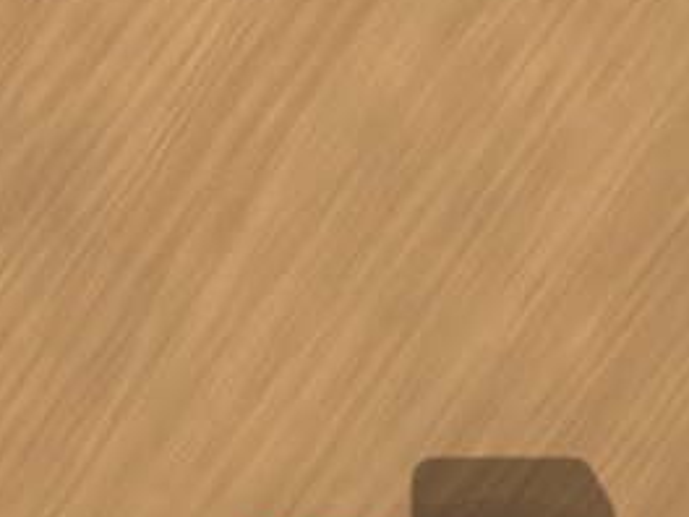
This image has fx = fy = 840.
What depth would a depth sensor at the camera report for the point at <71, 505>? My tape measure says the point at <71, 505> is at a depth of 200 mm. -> 200 mm.
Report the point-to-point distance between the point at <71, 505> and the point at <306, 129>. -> ~105 mm.
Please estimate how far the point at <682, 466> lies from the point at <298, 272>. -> ~103 mm.
